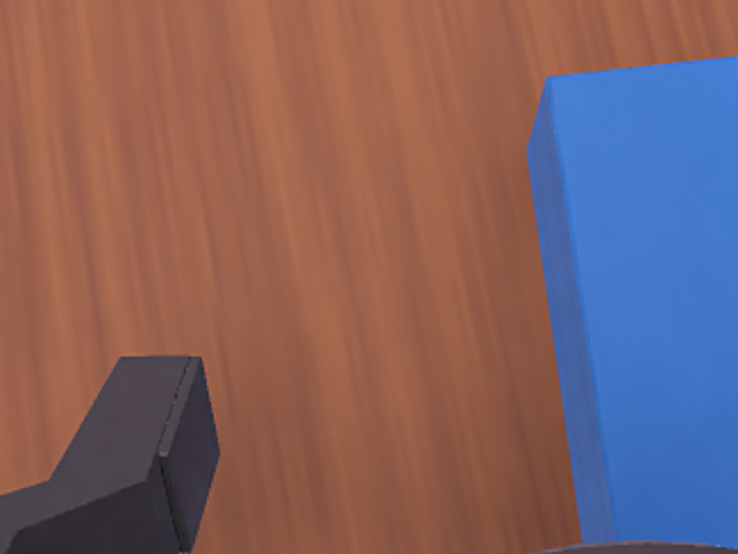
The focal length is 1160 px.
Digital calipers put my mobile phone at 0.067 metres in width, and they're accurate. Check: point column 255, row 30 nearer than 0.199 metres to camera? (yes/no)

No.

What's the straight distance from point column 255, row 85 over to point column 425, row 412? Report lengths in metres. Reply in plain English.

About 0.073 metres, straight-line.

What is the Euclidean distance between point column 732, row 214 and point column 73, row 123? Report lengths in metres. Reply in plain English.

Roughly 0.129 metres in a straight line.

